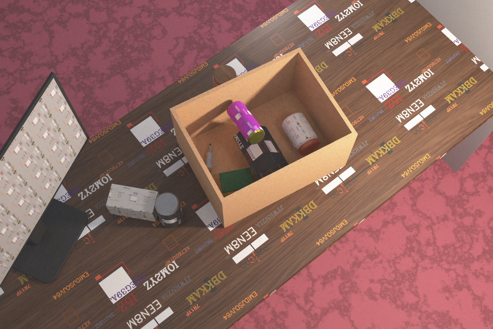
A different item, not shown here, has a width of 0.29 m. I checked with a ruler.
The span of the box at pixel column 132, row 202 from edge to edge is 0.08 m.
